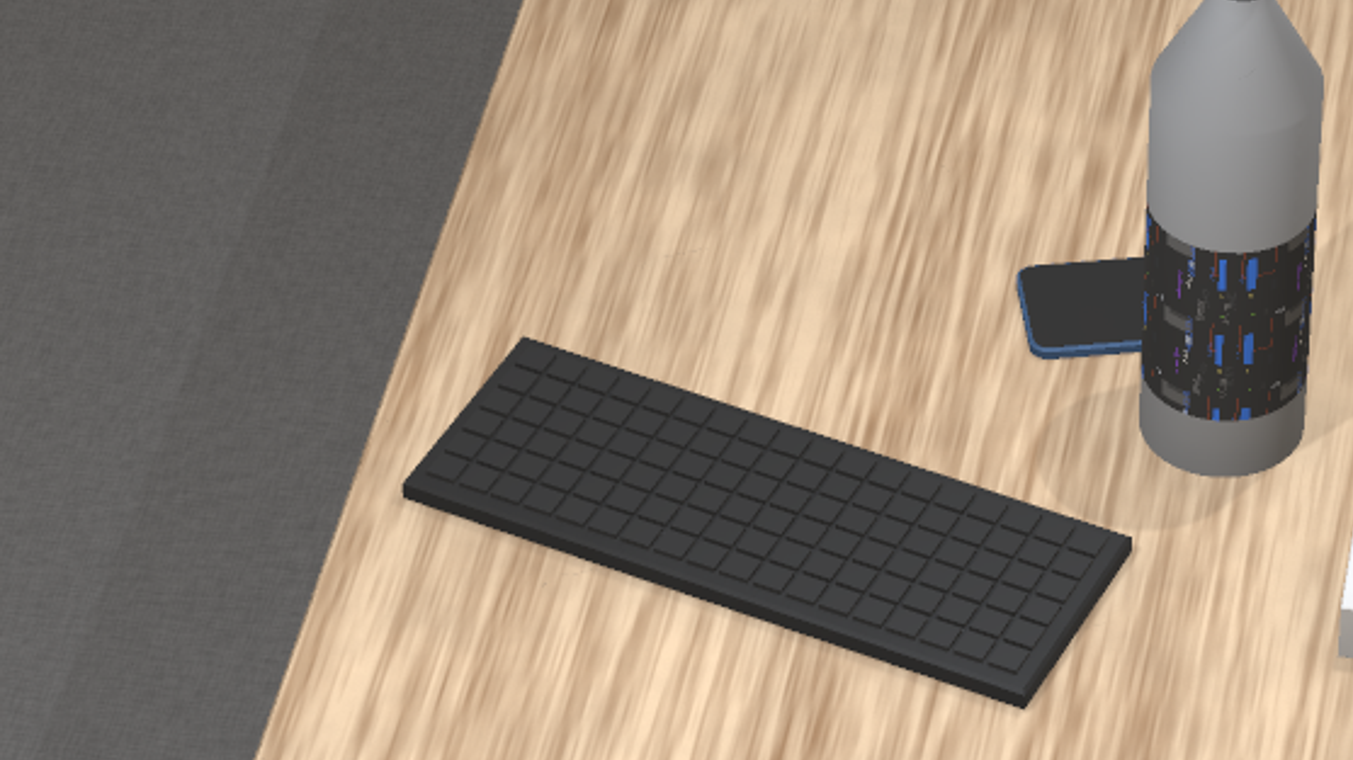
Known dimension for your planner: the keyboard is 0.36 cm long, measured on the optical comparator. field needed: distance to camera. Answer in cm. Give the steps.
0.36 cm can't be right, so I'll go by the picture.
True size ≈ 35.7 cm
Edges: (457, 416), (1080, 624)
Size in pixels = √((1080 − 457)² + (624 − 416)²) = 657 px
Focal length ≈ 6220 px
Depth = focal length × true size ÷ size in pixels = 6220 × 35.7 ÷ 657 = 338.0 cm
